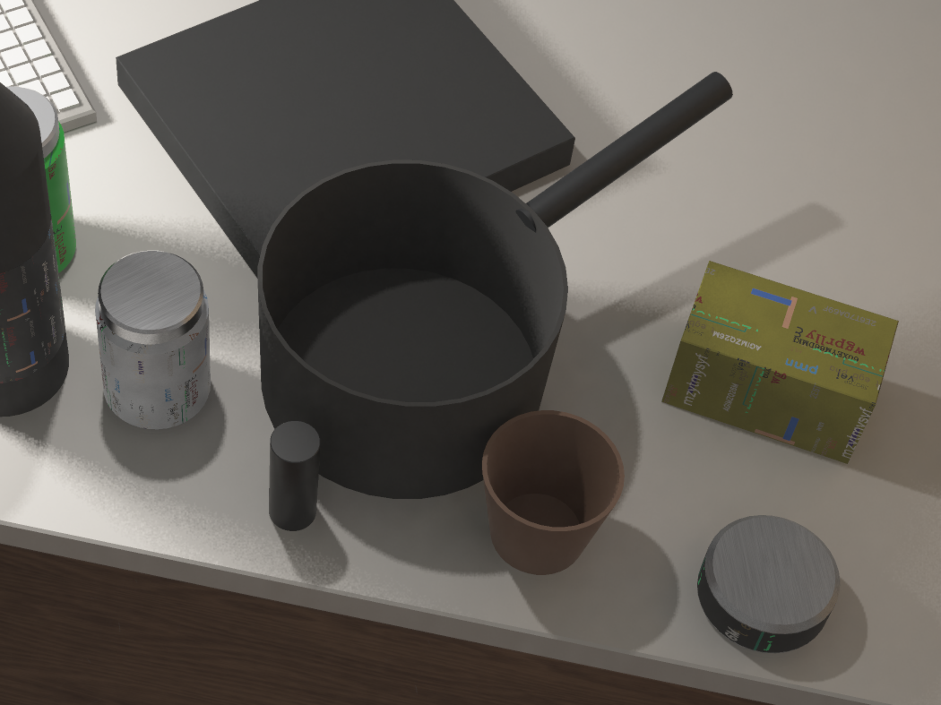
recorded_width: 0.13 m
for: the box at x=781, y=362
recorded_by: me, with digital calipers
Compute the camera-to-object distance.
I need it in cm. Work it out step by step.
True size = 13.0 cm (from the question)
Edges: (685, 329), (878, 394)
Apparent size = √((878 - 685)² + (394 - 329)²) = 204 px
Focal length ≈ 1940 px
Depth = focal length × true size / apparent size = 1940 × 13.0 / 204 = 123.6 cm
